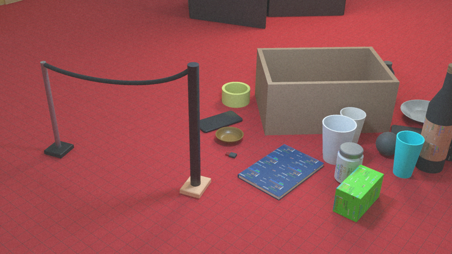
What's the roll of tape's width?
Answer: 0.09 m
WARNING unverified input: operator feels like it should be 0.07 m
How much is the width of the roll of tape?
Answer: 0.09 m
